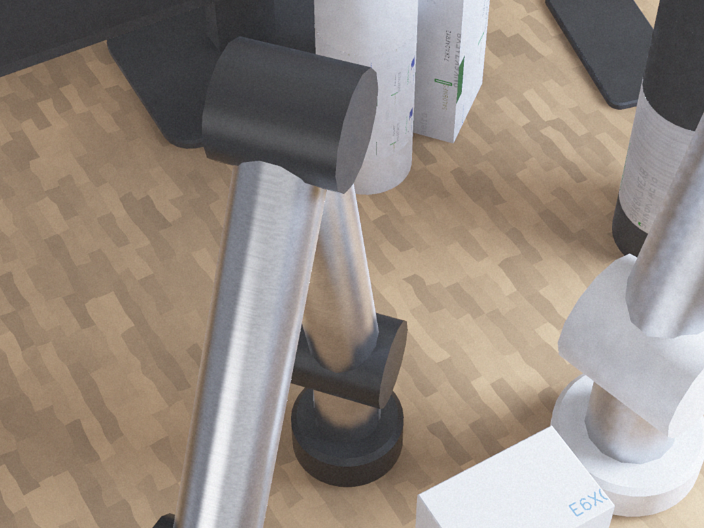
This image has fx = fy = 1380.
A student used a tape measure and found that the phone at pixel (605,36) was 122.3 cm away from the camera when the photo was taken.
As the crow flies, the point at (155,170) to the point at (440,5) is 27.3 cm.
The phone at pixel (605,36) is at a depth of 122.3 cm.
